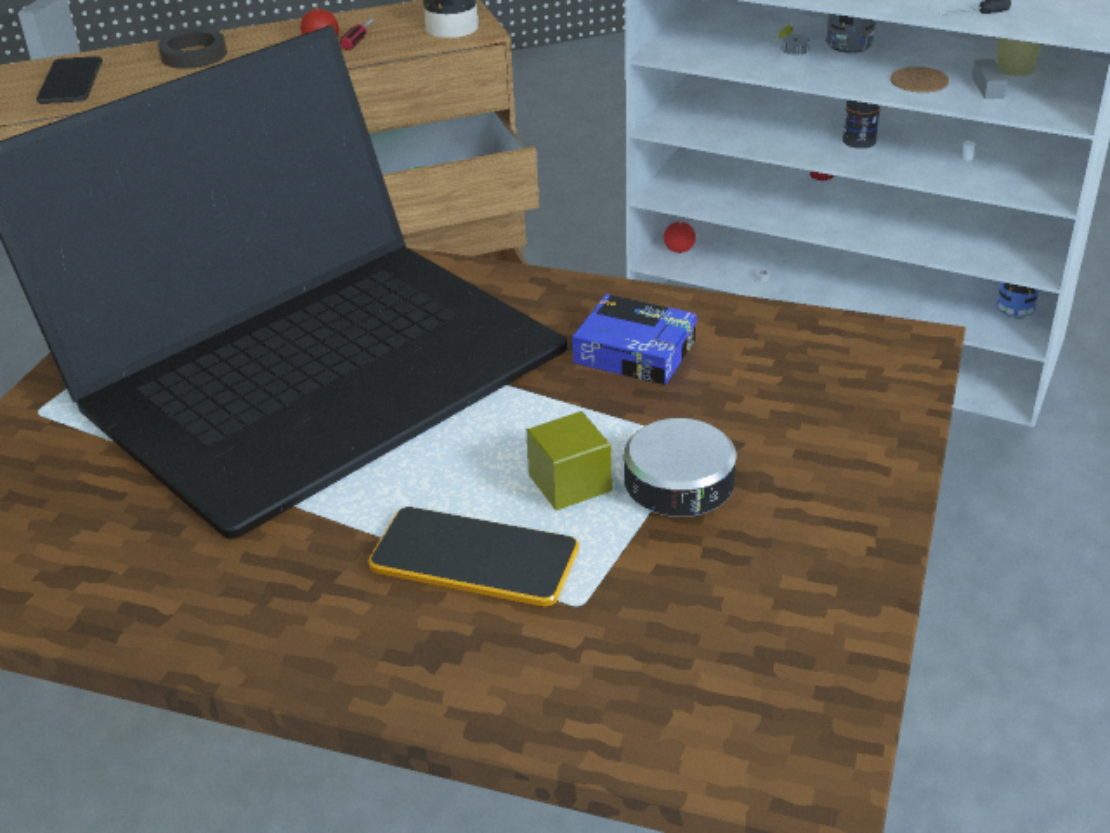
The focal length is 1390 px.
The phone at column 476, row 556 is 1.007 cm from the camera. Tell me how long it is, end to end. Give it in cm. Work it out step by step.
1.007 cm can't be right, so I'll go by the picture.
Distance from the camera ≈ 100.7 cm
Opposite edges: (383, 536), (568, 573)
Span in the image = √((568 − 383)² + (573 − 536)²) = 189 px
Physical span = distance from the camera × span in the image ÷ focal length = 100.7 × 189 ÷ 1390 = 13.7 cm
